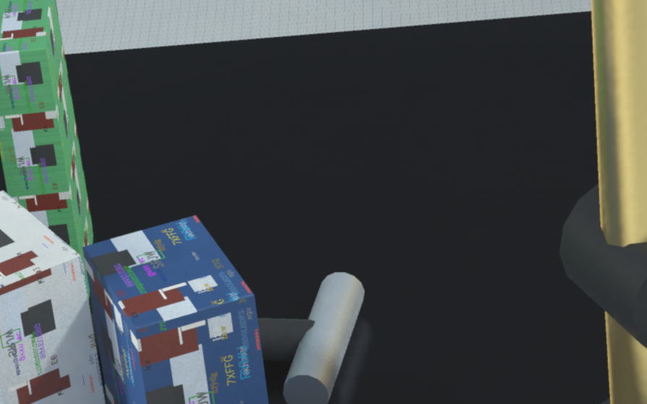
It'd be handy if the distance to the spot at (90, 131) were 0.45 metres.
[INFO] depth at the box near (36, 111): 1.68 metres
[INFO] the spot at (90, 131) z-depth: 1.95 metres
